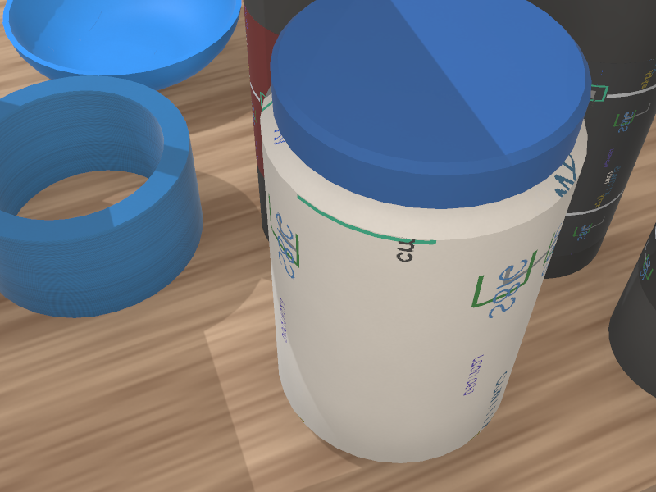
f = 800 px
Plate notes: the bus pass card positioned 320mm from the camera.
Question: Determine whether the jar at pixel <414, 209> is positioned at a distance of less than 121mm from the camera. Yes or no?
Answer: No

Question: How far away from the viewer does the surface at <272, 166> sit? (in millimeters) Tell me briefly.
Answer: The camera sees the surface at <272, 166> at a depth of 206mm.

